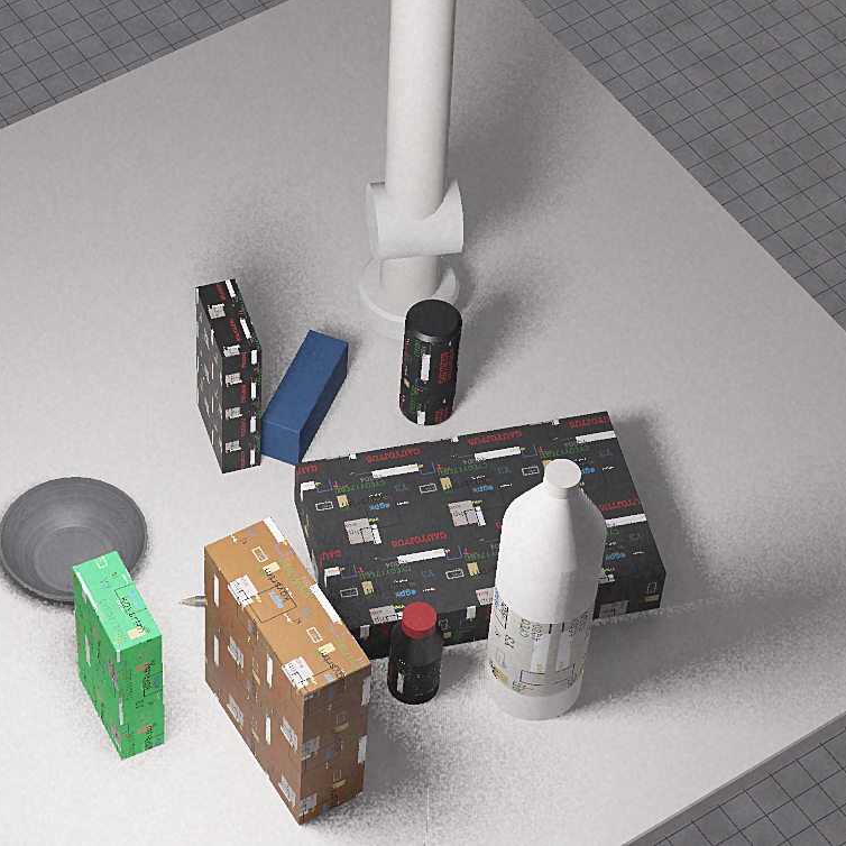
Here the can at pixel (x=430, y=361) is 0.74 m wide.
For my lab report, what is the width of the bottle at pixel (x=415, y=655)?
Approx. 0.05 m.
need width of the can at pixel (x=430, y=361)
That 0.74 m doesn't fit this picture. I'd estimate 0.05 m.
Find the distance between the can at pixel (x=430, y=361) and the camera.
Approx. 2.81 m.
